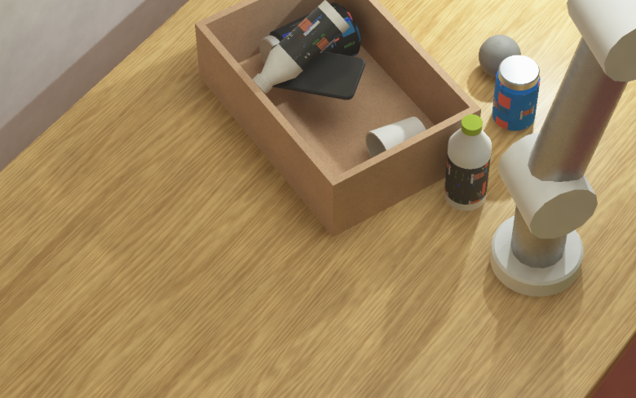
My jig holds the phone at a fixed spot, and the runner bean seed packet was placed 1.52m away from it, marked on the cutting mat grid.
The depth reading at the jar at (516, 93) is 2.61m.
